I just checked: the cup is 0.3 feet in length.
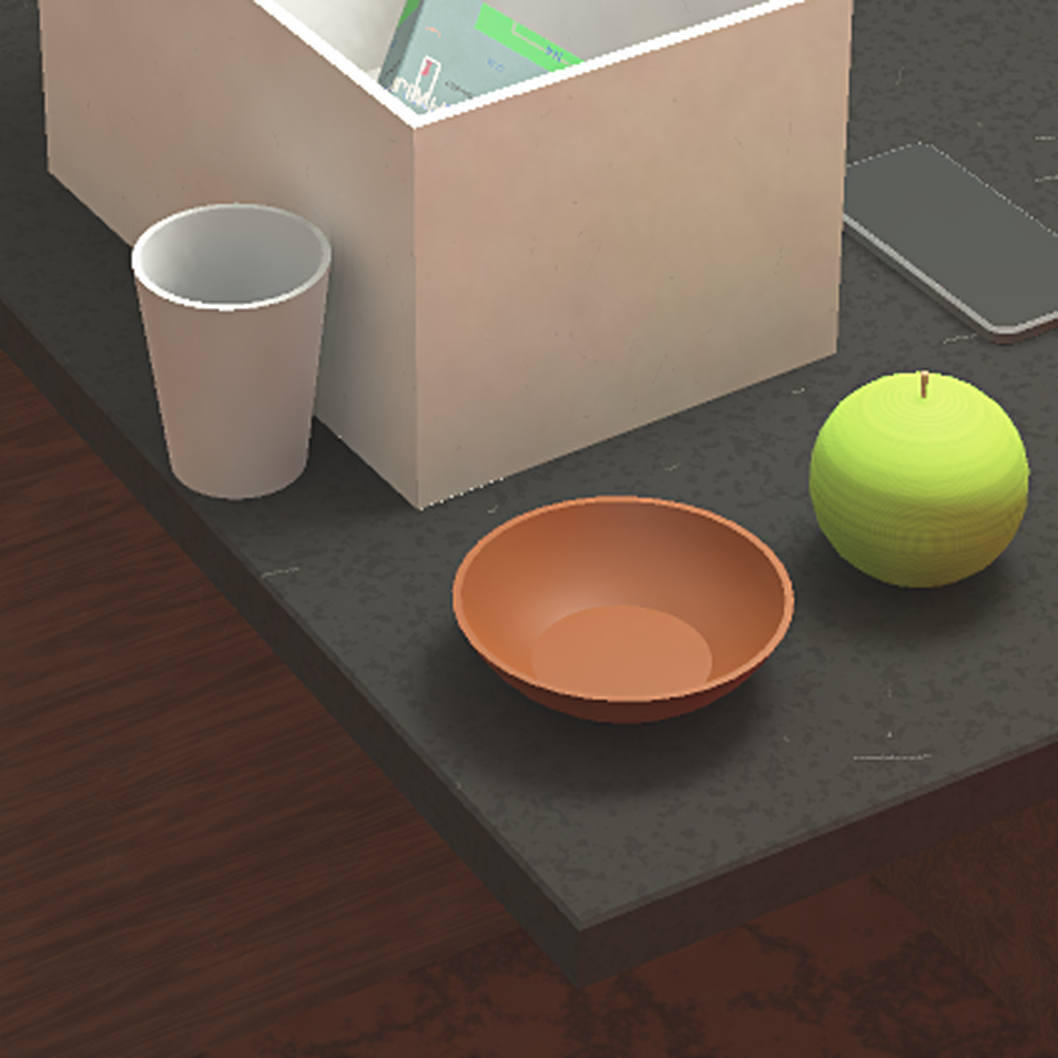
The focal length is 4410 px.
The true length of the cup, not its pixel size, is 0.3 feet.
